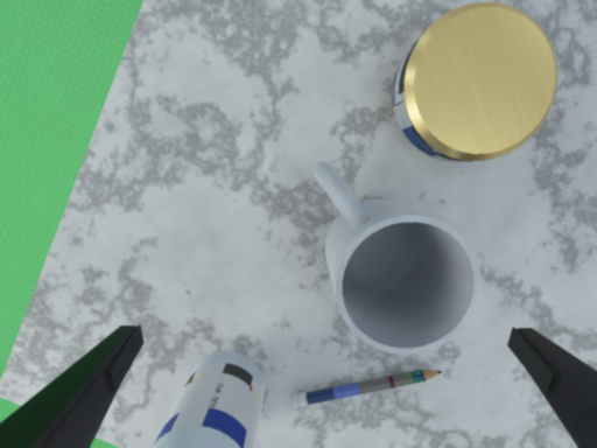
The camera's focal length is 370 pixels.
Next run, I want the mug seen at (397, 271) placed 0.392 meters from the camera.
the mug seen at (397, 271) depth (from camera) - 0.25 meters
